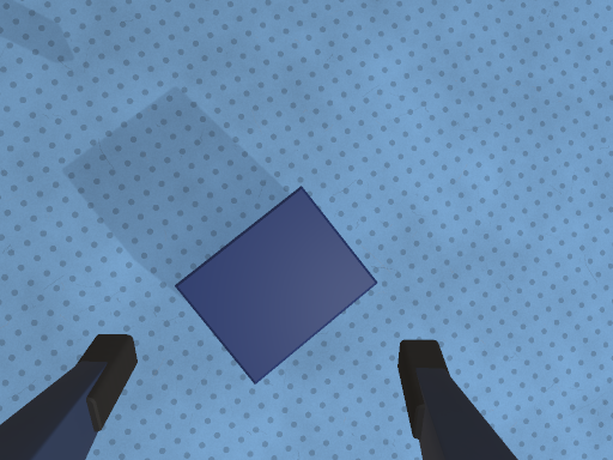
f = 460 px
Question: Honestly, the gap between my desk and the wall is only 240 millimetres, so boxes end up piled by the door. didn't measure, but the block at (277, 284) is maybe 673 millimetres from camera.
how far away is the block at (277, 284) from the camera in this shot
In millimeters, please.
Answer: 185 millimetres.

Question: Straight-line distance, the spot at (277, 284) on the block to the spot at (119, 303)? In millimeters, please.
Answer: 89 millimetres.

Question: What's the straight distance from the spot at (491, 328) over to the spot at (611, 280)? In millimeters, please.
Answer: 72 millimetres.

